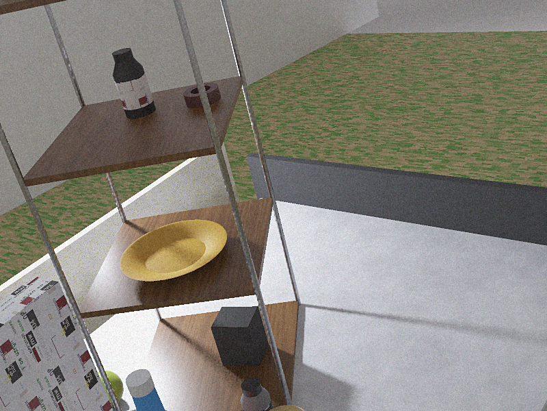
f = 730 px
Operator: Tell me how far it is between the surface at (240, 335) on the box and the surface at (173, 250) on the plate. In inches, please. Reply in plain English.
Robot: Close to 7.4 inches.
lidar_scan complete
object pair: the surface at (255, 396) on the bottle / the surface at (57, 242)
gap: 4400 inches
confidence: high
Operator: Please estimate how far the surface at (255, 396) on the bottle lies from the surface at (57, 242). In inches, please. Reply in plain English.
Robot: 4400 inches can't be right. It looks like about 111 inches.
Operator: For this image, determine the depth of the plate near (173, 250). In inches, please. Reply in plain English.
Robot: Somewhere near 47.9 inches.
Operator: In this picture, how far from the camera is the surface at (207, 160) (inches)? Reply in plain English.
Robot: Around 72.4 inches.
